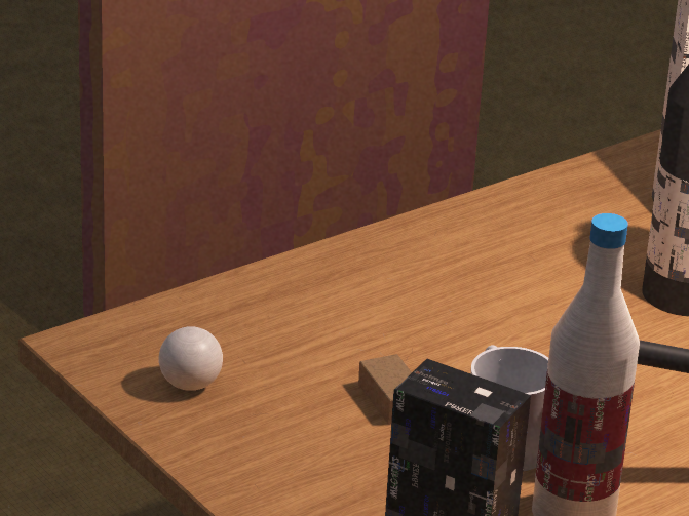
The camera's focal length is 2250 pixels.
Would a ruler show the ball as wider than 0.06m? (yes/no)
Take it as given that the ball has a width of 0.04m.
no
